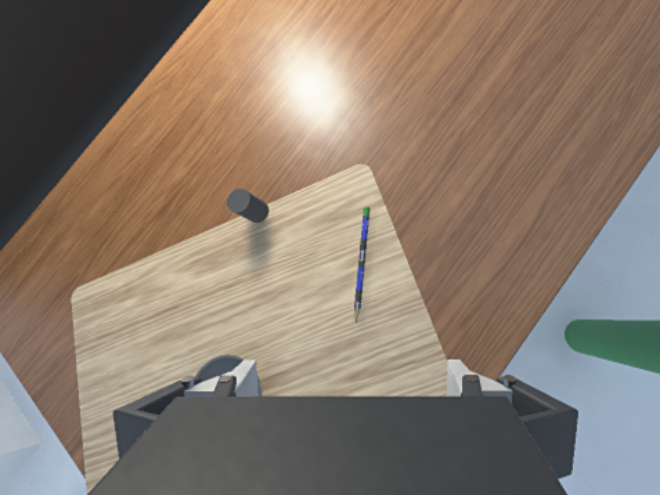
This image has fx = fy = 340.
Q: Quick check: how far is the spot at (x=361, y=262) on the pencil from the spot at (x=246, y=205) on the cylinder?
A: I get 16 centimetres.
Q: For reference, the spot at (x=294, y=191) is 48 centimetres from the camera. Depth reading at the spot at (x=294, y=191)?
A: That's 48 centimetres.
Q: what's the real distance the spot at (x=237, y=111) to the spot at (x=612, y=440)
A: Straight line: 114 centimetres.
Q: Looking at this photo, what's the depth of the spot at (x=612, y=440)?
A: The depth is 79 centimetres.
